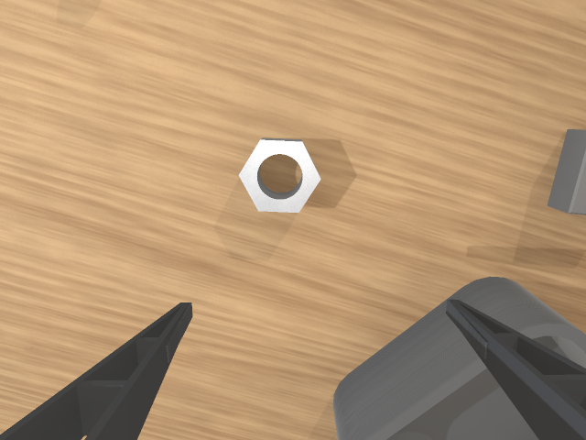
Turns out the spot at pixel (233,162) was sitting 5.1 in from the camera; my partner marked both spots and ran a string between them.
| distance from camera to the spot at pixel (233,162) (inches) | 5.1 |
